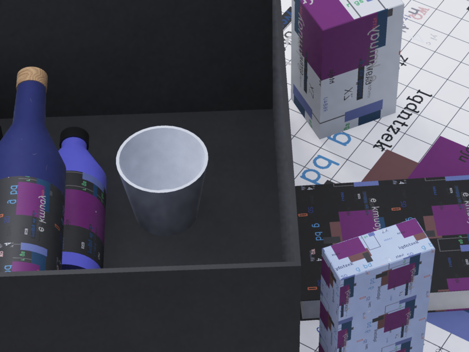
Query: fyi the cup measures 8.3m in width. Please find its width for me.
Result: Roughly 0.08m. The 8.3m figure must have the wrong number or unit.
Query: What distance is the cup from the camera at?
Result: about 1.5m
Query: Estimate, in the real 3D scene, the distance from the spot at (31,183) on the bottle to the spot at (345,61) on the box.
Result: about 0.36m
